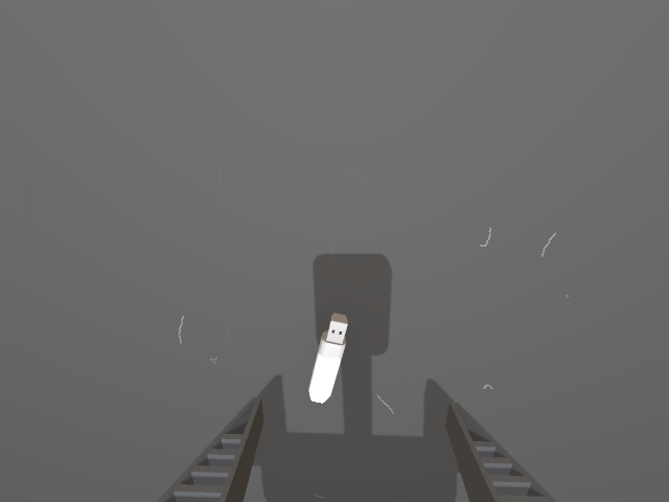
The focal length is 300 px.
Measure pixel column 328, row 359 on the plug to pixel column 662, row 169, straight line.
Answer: ~6.3 inches
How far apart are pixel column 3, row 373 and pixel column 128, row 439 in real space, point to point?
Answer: It comes to 3.1 inches.
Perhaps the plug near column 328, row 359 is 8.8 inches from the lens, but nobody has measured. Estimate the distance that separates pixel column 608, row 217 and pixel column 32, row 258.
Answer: 10.3 inches
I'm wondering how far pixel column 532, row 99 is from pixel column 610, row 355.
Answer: roughly 5.3 inches
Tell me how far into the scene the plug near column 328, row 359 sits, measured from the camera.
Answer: 5.7 inches, roughly.
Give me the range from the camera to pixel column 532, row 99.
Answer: Looks like 4.3 inches.
